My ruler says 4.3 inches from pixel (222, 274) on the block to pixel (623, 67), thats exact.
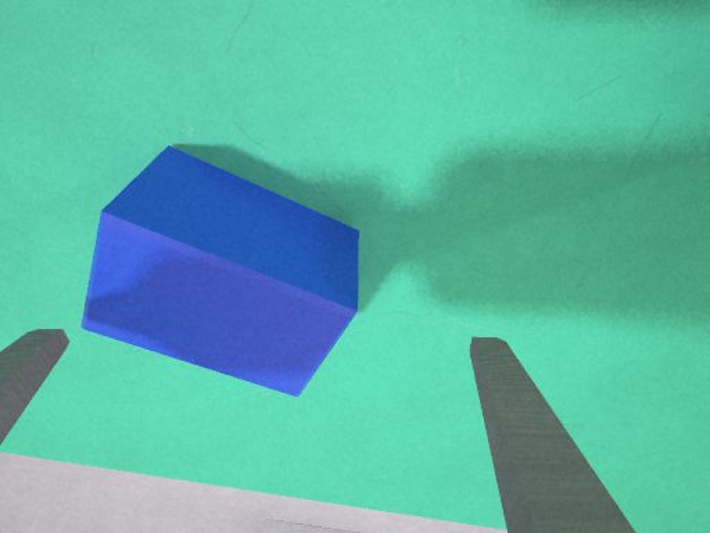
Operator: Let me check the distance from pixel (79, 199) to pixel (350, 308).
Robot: About 3.6 inches.
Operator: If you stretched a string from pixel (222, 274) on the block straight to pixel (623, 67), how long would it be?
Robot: 4.3 inches.
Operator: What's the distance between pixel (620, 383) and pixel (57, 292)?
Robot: About 8.7 inches.
